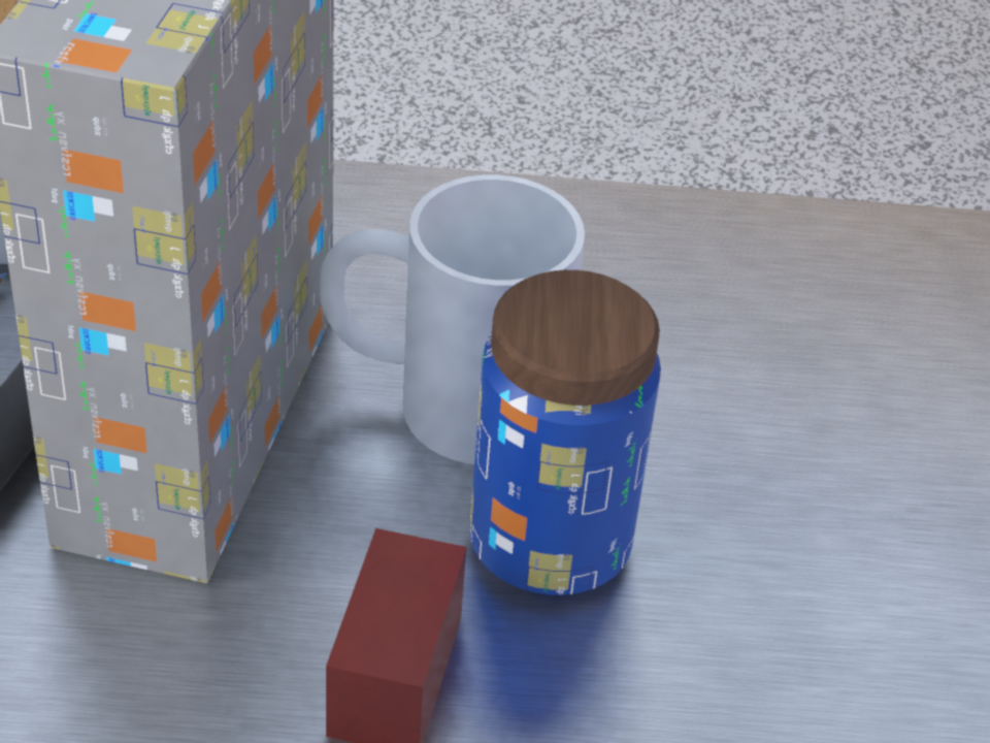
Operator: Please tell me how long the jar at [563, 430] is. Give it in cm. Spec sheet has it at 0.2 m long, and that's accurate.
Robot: 20 cm
